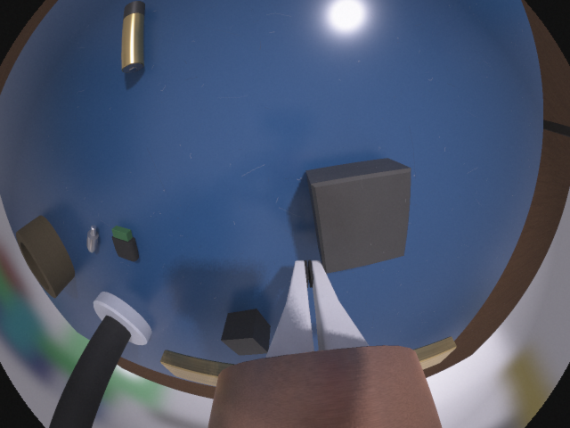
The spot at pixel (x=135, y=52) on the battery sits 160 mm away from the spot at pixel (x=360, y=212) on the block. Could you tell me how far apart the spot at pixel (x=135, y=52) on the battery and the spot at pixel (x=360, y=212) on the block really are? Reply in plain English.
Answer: The distance from the spot at pixel (x=135, y=52) on the battery to the spot at pixel (x=360, y=212) on the block is 160 mm.
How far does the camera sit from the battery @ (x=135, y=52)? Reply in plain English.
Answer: The camera is separated from the battery @ (x=135, y=52) by 67 mm.
